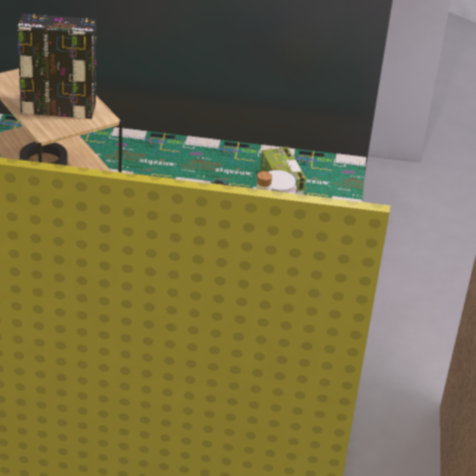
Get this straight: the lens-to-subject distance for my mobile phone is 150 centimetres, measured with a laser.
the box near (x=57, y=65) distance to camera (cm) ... 261
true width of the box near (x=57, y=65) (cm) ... 16
